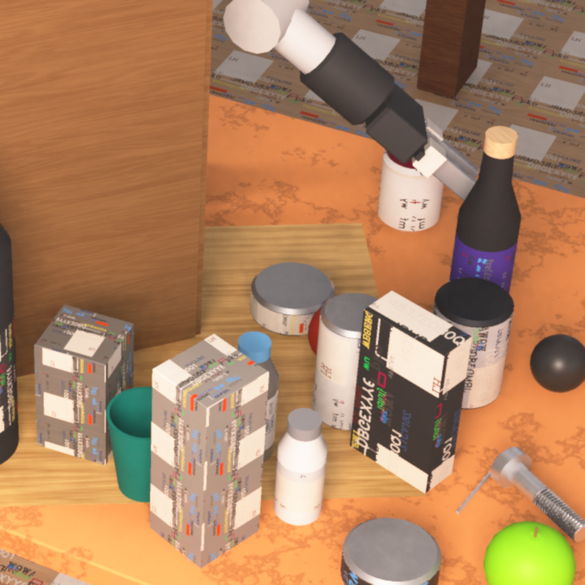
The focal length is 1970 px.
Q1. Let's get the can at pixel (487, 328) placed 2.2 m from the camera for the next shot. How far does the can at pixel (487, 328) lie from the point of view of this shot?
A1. 1.83 m

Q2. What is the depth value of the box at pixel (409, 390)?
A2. 1.76 m

